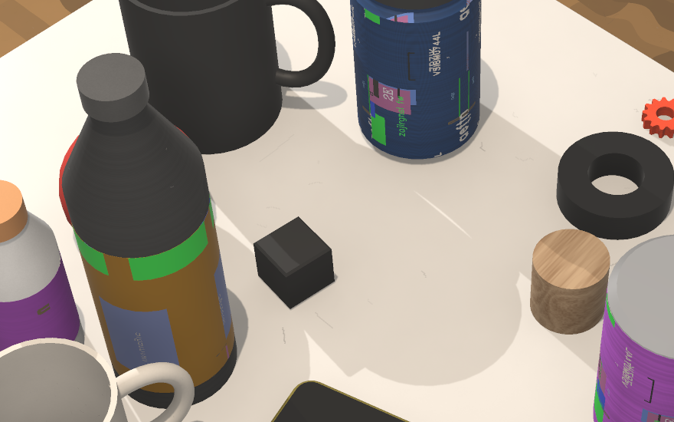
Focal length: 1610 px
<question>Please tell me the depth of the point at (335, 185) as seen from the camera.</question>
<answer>94.3 centimetres</answer>
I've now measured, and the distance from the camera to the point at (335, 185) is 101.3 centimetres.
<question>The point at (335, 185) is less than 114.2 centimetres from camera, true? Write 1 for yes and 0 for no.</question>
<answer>1</answer>
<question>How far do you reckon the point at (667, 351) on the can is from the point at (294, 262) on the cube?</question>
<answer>24.5 centimetres</answer>
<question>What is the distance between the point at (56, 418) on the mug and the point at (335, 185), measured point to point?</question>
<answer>23.6 centimetres</answer>
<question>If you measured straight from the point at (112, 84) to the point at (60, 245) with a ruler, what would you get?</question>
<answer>25.6 centimetres</answer>
